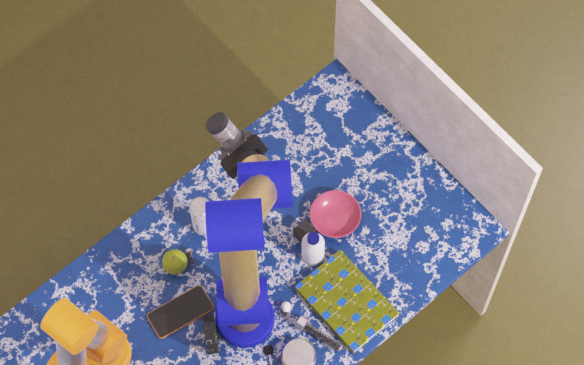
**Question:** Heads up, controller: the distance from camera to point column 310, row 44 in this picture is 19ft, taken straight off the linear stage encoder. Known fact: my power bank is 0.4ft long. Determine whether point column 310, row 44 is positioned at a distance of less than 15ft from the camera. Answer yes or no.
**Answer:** No.

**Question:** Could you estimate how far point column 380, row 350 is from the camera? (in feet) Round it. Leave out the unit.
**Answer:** 17

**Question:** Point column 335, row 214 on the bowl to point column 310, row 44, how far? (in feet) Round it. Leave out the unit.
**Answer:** 5

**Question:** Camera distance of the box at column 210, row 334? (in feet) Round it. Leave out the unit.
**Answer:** 14

